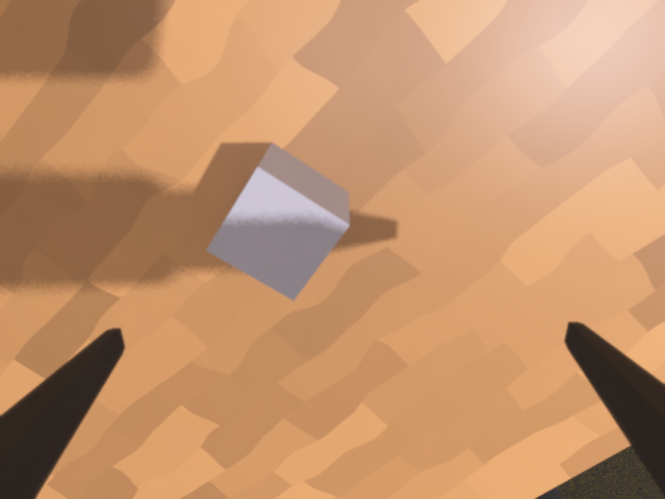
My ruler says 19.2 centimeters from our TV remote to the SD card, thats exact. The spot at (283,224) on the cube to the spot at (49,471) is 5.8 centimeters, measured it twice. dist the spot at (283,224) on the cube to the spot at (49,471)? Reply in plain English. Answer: The vector from the spot at (283,224) on the cube to the spot at (49,471) has a length of 5.8 centimeters.
